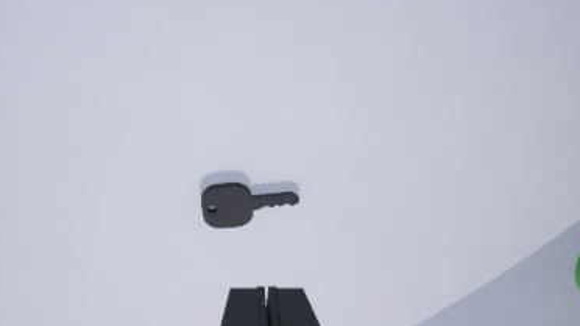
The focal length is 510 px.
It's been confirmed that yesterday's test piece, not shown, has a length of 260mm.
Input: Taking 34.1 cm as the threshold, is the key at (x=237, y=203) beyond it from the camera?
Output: no
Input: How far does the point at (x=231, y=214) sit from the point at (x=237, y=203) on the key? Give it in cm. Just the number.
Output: 0.6
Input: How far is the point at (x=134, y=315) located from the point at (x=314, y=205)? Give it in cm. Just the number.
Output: 10.6
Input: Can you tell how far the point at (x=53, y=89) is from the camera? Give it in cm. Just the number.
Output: 17.1
